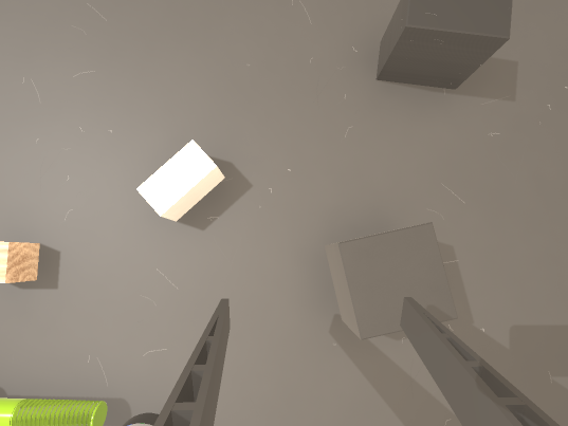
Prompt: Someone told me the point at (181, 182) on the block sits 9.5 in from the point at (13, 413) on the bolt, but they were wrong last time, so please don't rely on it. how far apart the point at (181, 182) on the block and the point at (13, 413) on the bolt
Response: about 7.7 in

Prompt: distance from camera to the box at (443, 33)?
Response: about 8.2 in

